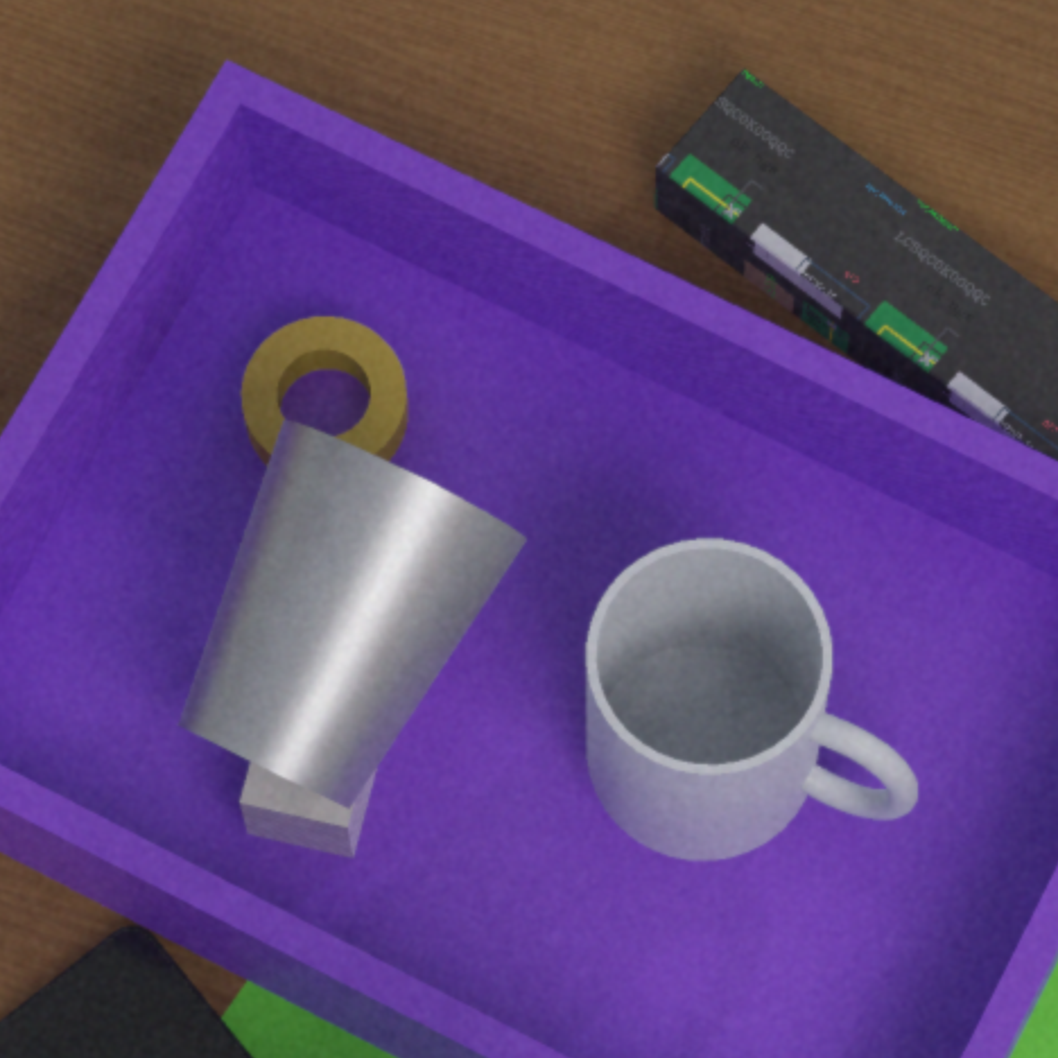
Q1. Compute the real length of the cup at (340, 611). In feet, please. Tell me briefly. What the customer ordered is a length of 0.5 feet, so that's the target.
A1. Roughly 0.3 feet at its longest.

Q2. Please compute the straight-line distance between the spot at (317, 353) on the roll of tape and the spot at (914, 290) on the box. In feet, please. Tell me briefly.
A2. Roughly 0.7 feet.

